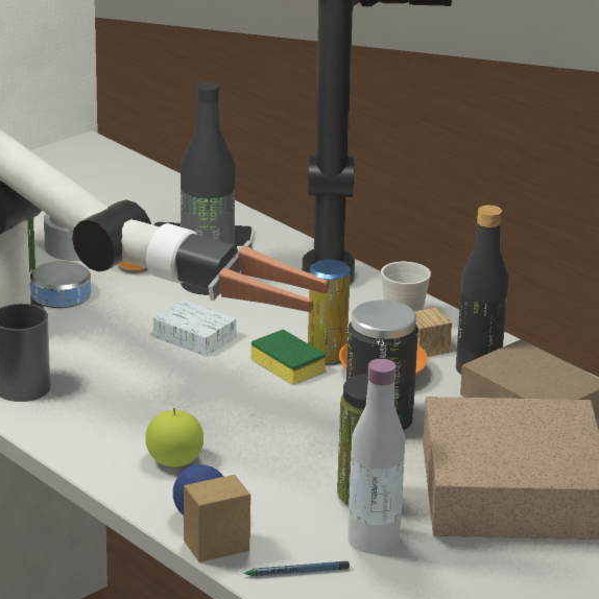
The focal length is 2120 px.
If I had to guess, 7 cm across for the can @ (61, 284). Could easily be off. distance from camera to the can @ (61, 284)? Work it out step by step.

Real span ≈ 8.3 cm
Edge pixels: (30, 284), (90, 284)
Span in the image = 90 − 30 = 60 px
Depth = focal length × real span / span in the image = 2120 × 8.3 / 60 = 293.3 cm
